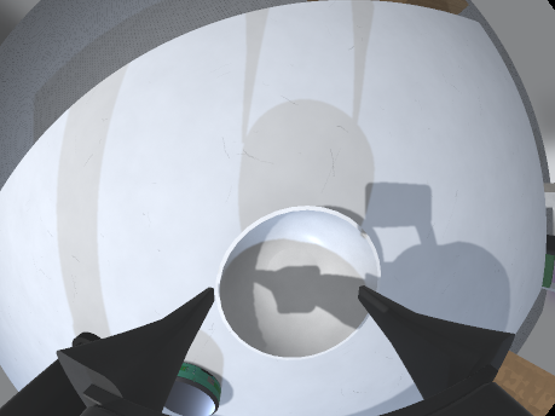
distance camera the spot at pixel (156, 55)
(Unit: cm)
18.4 cm
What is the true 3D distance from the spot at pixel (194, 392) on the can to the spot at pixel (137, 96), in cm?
33.8 cm
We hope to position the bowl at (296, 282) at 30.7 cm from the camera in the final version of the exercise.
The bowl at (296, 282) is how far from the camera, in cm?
20.2 cm
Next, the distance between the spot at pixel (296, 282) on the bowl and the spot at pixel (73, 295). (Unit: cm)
29.6 cm
